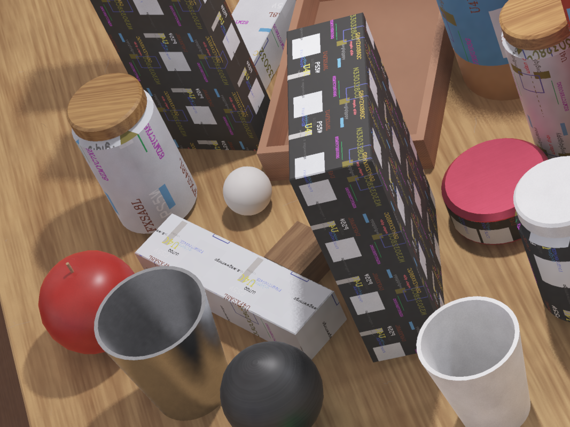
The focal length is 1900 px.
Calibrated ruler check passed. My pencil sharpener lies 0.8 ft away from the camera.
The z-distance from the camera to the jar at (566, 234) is 4.2 ft.
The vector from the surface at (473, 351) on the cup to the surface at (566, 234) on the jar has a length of 0.4 ft.
